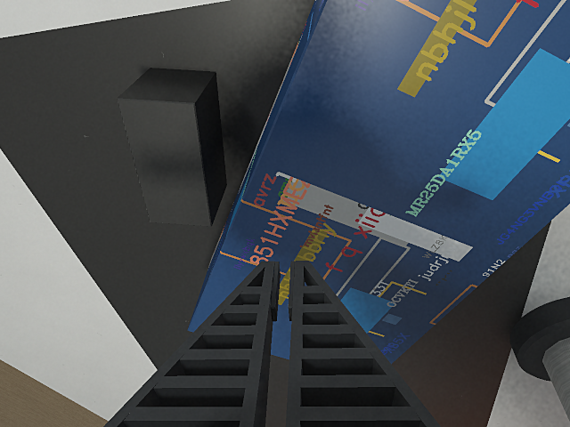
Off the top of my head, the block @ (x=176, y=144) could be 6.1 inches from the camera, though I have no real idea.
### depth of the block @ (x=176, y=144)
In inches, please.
~7.2 inches

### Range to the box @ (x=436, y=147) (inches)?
~5.7 inches

